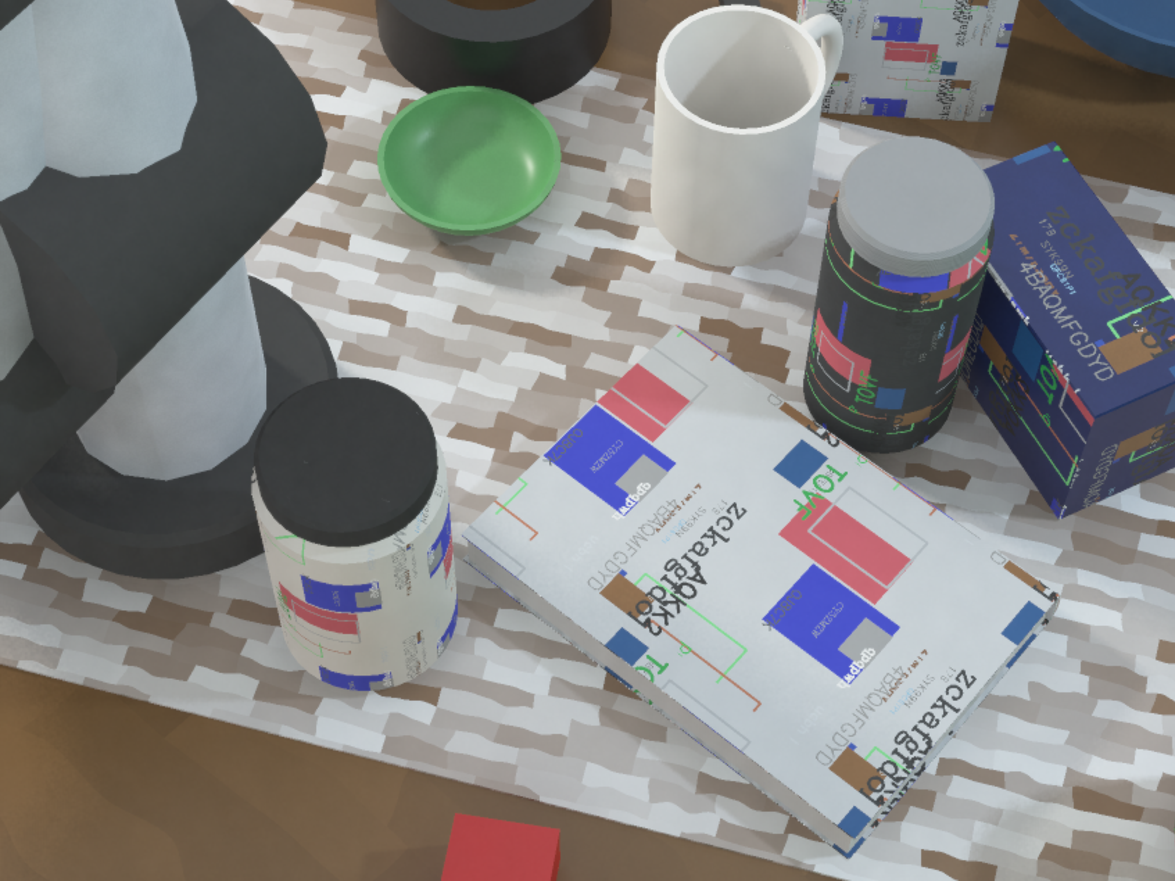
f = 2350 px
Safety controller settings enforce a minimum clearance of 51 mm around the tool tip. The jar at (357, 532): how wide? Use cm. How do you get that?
Distance from the camera ≈ 87.6 cm
Edge pixels: (265, 554), (448, 513)
Size in the image = √((448 - 265)² + (554 - 513)²) = 188 px
Physical size = distance from the camera × size in the image / focal length = 87.6 × 188 / 2350 = 7.0 cm
